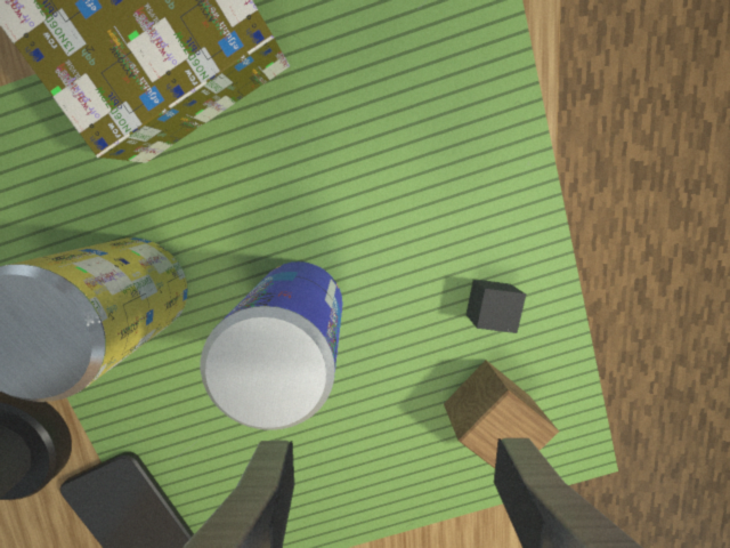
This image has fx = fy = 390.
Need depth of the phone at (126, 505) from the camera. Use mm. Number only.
337
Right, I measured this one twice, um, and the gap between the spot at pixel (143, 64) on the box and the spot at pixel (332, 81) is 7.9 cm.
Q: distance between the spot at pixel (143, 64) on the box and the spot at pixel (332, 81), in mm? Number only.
79
